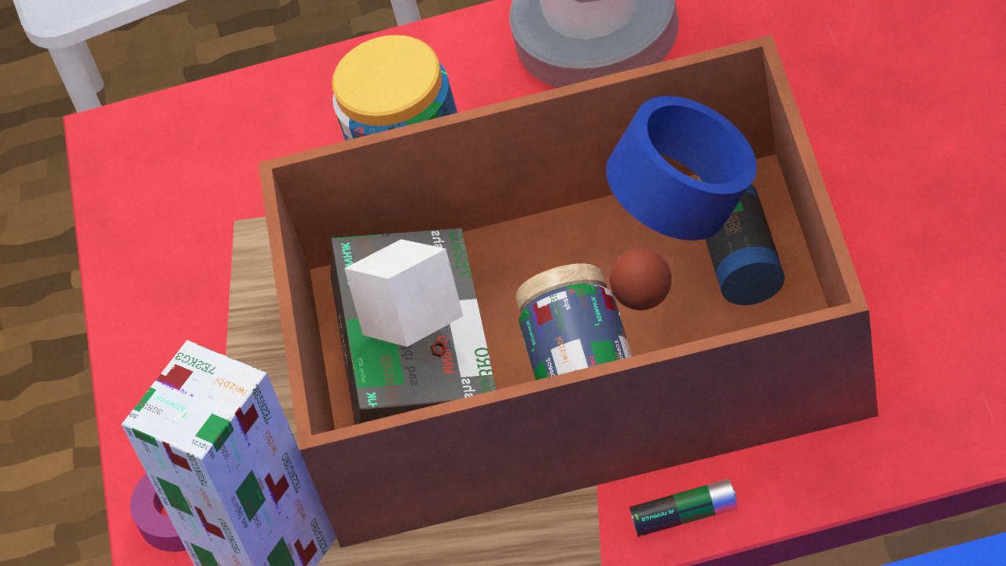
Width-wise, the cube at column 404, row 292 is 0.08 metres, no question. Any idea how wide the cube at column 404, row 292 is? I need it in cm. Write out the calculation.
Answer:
Real span = 8.0 cm (as stated)
So the width is 8.0 cm.
